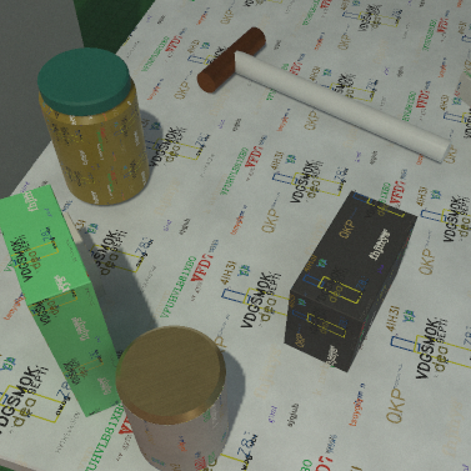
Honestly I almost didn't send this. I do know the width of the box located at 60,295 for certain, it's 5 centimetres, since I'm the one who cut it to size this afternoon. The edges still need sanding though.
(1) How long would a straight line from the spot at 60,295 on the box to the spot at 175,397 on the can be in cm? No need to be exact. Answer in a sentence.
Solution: It comes to 13 centimetres.
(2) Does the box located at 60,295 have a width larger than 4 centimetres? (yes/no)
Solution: Yes
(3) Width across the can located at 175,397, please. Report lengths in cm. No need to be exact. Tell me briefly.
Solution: 9 centimetres wide.
